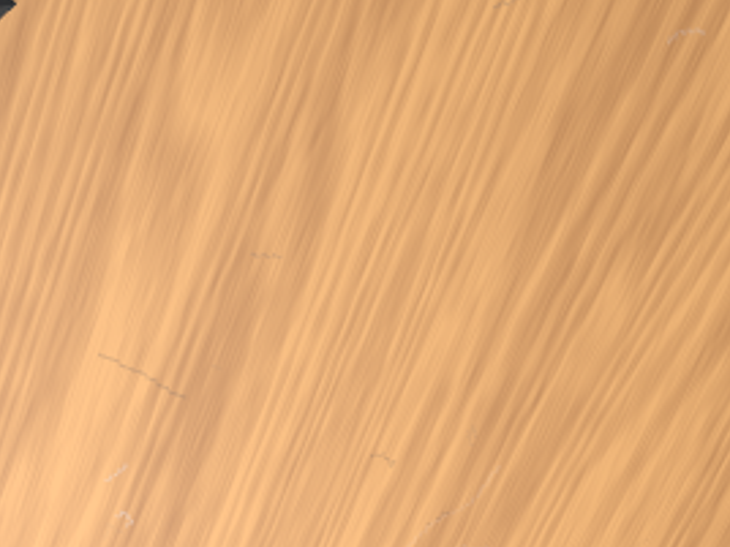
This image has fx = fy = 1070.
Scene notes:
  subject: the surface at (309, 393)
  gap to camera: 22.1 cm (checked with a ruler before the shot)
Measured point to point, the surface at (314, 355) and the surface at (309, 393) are 0.9 cm apart.
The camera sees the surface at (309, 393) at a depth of 22.1 cm.
